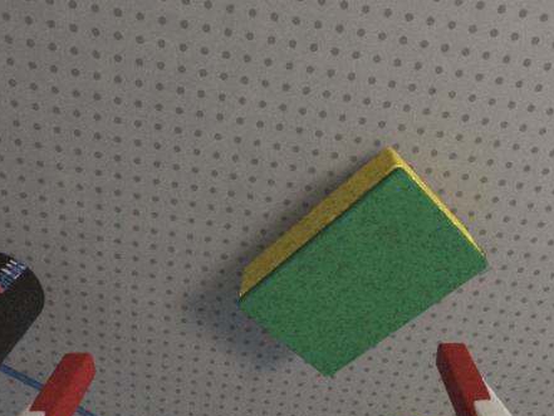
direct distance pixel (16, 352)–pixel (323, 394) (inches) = 8
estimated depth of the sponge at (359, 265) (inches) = 8
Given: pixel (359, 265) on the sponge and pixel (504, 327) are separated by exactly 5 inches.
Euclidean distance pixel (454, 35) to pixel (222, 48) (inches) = 4
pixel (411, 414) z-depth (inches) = 13
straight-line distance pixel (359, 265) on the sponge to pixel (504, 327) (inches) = 5
